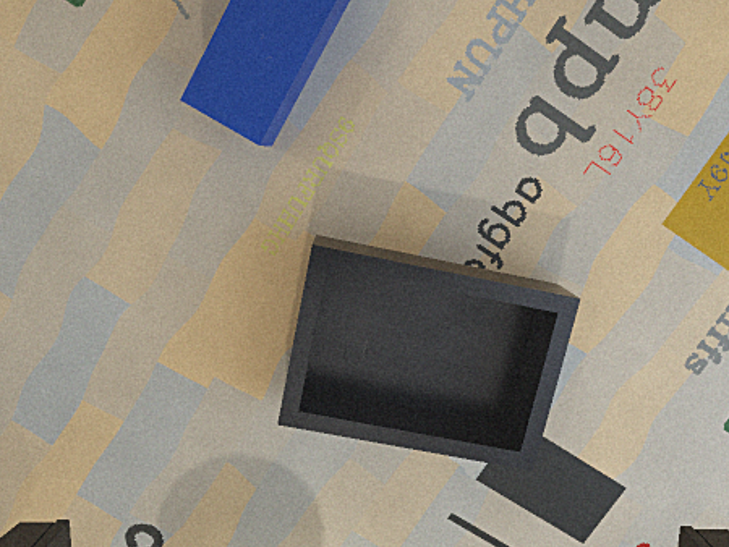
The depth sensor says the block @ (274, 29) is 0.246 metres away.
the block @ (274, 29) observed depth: 0.246 metres.
